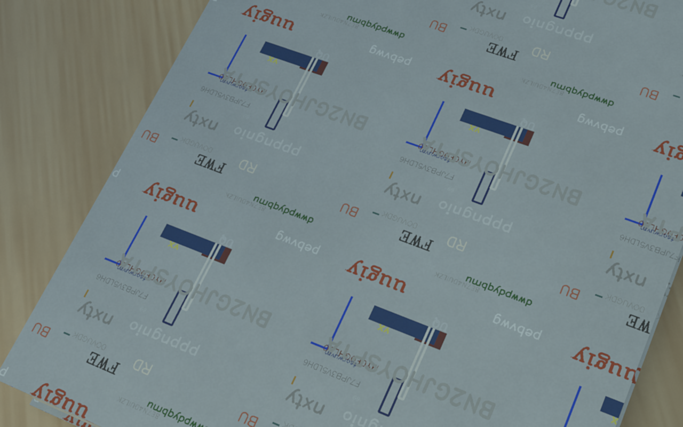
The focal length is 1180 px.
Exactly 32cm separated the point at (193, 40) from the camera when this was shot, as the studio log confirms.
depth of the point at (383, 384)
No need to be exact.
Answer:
about 28cm
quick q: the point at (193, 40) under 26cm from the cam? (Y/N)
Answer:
N
